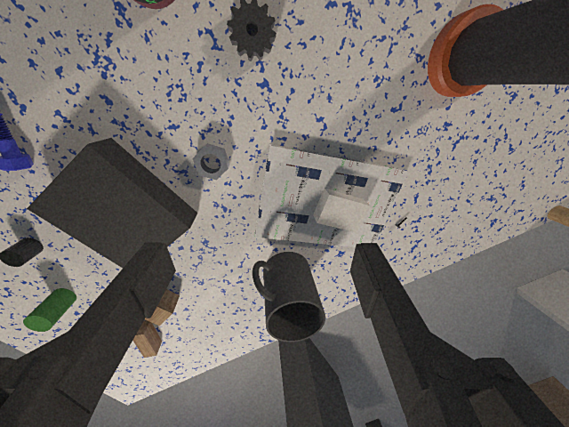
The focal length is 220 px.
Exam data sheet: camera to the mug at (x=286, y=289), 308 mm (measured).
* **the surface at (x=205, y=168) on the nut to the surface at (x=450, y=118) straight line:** 344 mm
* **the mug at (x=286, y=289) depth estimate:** 308 mm
